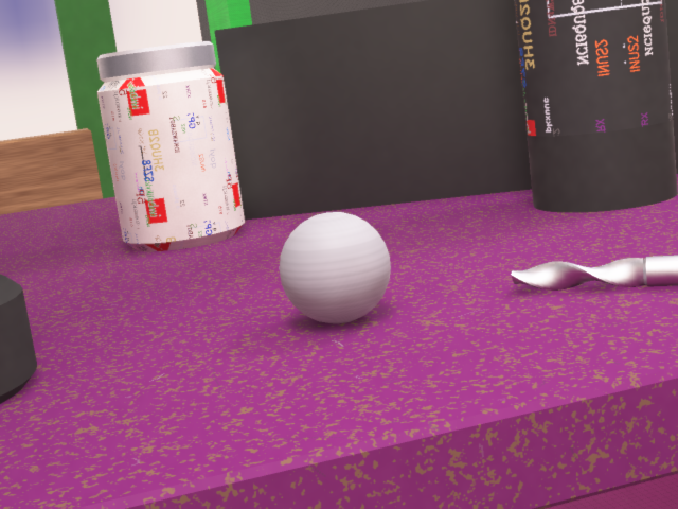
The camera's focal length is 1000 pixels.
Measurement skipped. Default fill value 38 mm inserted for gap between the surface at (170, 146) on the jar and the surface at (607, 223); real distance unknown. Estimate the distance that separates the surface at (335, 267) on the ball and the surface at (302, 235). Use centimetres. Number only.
1.8
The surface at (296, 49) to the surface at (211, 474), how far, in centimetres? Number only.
41.7
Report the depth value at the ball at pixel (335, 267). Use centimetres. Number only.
33.9
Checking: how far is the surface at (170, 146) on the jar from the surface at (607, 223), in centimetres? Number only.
23.5
